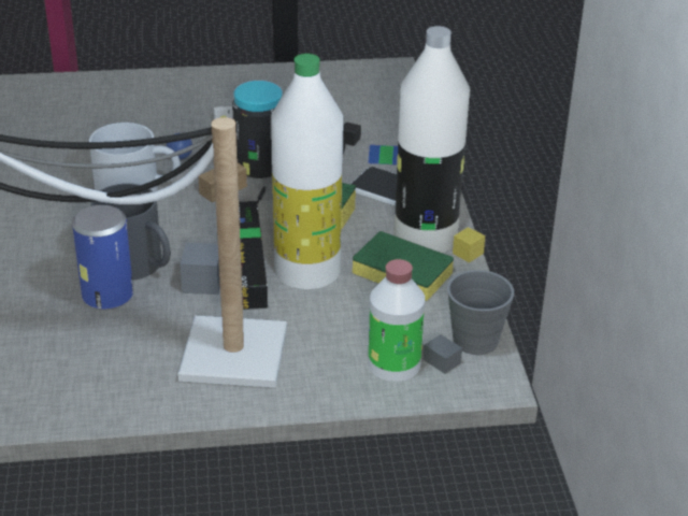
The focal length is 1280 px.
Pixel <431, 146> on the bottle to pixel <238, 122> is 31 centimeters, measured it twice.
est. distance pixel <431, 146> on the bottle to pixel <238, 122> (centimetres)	31
